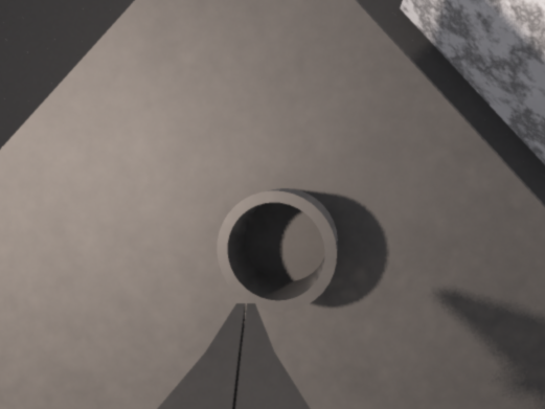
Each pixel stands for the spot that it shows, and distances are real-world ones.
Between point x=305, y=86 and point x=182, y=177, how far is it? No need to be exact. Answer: roughly 0.14 meters
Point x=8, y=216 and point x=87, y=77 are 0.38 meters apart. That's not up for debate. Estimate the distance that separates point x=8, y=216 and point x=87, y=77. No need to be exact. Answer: 0.38 meters
